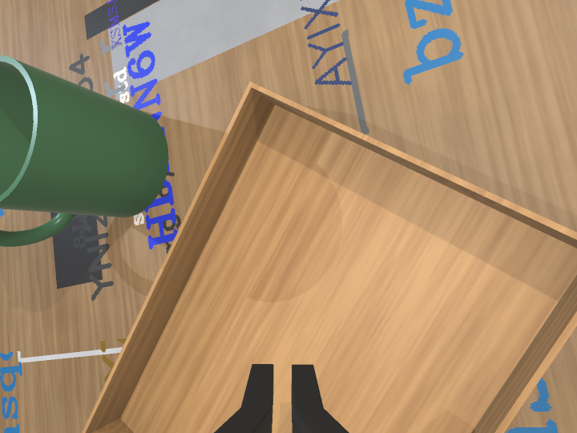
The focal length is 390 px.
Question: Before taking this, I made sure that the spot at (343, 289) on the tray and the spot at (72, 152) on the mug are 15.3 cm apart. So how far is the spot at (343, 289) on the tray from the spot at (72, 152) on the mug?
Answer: 15.3 cm

